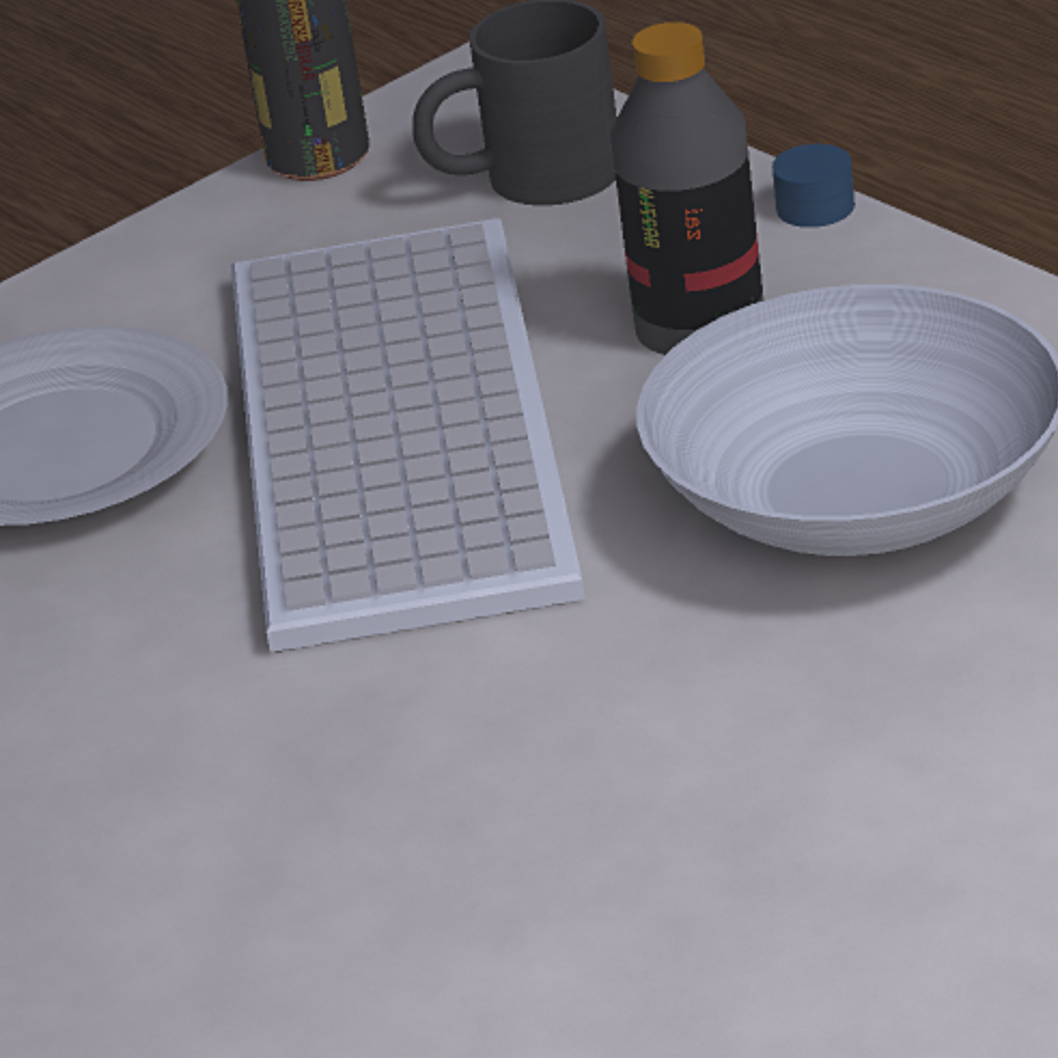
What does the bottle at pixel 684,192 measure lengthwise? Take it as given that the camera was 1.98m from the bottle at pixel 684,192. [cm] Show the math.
Distance from the camera = 198.0 cm, as given
Edges: (665, 25), (700, 326)
Size in pixels = sqrt((700 - 665)^2 + (326 - 25)^2) = 303 px
Focal length: about 3680 px
Real size = distance from the camera * size in pixels / focal length = 198.0 * 303 / 3680 = 16.3 cm
